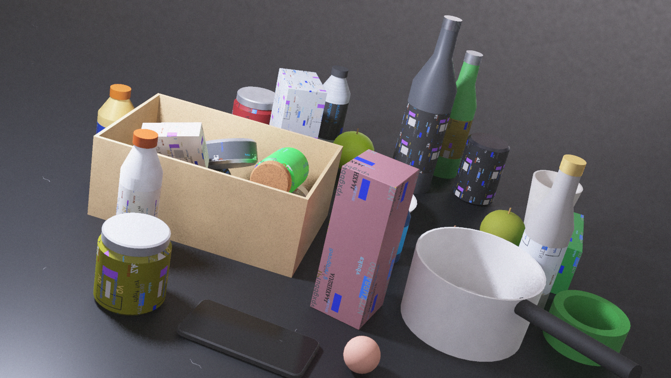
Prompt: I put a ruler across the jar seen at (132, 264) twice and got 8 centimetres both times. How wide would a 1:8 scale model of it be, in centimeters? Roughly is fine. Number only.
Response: 1

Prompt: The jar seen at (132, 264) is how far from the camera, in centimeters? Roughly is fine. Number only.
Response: 89

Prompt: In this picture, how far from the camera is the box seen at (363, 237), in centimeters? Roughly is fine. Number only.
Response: 95

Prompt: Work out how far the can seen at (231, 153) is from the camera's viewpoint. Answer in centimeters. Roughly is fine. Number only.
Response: 112

